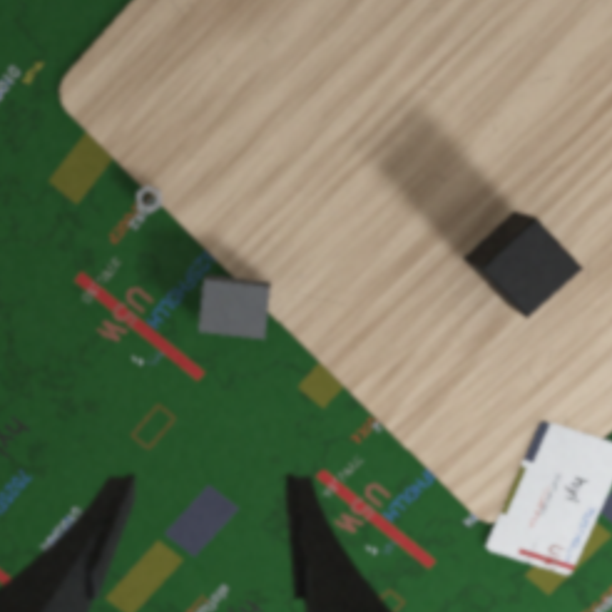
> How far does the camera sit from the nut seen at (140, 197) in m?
I'd estimate 0.394m.
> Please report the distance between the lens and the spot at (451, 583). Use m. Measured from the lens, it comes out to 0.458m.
That's 0.458m.
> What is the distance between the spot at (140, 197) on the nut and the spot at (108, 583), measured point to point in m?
It comes to 0.24m.
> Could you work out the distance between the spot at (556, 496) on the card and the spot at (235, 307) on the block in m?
It comes to 0.22m.
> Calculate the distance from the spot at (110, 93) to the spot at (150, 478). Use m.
Straight line: 0.223m.
